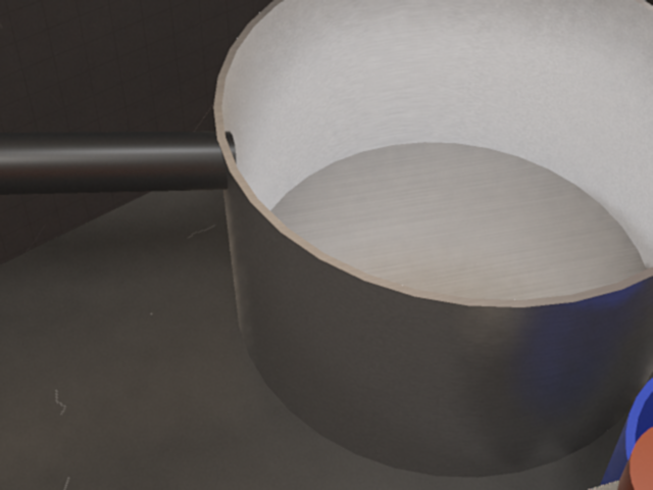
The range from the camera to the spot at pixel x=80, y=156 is 0.387 m.
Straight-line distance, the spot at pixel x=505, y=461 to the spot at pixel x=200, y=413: 0.127 m.
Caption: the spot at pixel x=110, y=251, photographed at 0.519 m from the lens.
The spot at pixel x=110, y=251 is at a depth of 0.519 m.
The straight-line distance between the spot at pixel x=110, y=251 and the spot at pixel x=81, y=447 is 0.106 m.
